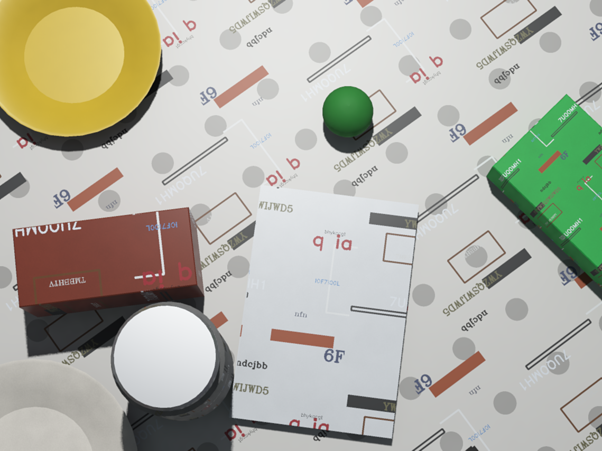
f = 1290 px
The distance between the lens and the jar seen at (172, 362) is 92.4 cm.
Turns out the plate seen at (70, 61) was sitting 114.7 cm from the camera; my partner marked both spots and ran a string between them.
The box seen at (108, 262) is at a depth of 104.3 cm.
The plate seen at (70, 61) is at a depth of 114.7 cm.
